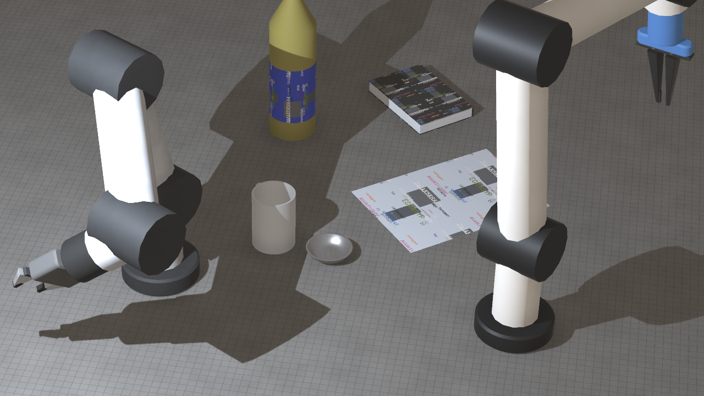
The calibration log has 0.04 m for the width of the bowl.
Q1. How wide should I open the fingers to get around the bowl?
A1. 0.04 m.

